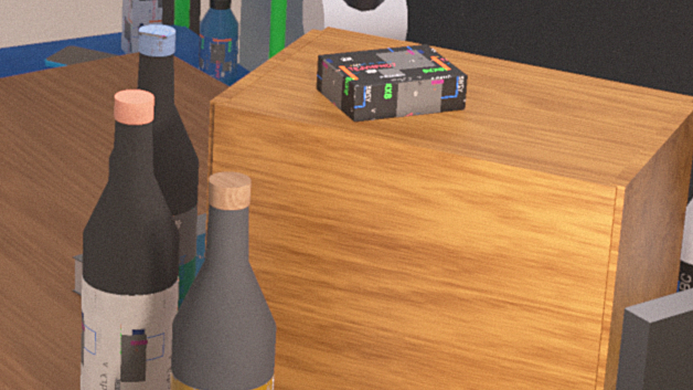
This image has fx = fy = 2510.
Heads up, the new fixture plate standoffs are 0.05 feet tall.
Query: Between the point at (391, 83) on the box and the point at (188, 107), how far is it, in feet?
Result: 3.1
